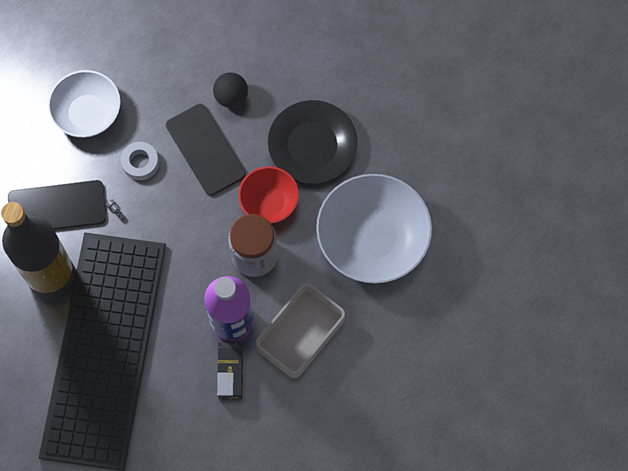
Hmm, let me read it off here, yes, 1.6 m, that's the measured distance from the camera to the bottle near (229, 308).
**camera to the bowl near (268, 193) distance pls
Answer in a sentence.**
In camera coordinates, the bowl near (268, 193) has a depth of 1.8 m.

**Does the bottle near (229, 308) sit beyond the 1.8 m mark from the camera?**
Nope.

